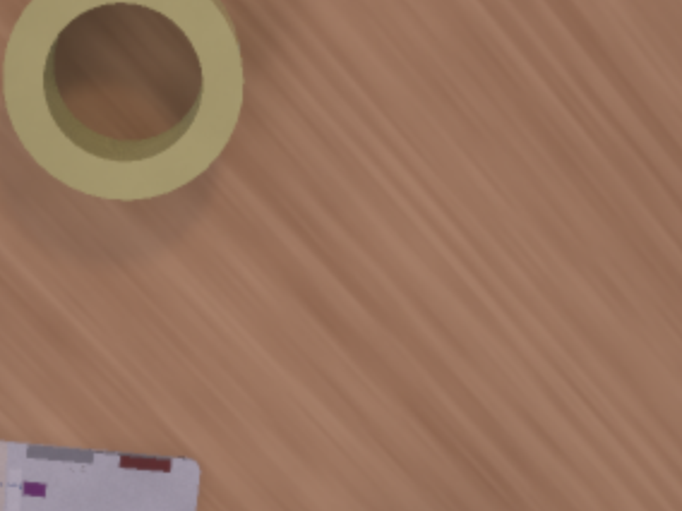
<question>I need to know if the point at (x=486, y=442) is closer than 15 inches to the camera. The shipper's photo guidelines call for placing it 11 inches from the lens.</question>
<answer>yes</answer>
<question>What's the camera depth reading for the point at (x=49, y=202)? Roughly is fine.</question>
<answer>12 inches</answer>
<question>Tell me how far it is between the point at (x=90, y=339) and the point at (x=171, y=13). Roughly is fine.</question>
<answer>3 inches</answer>
